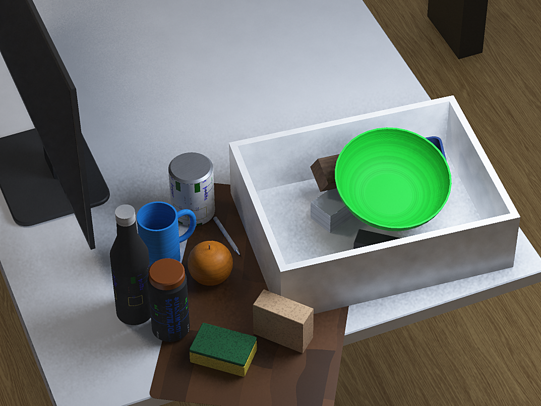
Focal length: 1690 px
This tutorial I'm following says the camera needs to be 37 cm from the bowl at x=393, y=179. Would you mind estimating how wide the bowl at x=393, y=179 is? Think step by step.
Distance from the camera ≈ 276.2 cm
Opposite edges: (353, 138), (432, 218)
Size in the image = √((432 - 353)² + (218 - 138)²) = 112 px
Physical size = distance from the camera × size in the image / focal length = 276.2 × 112 / 1690 = 18.3 cm
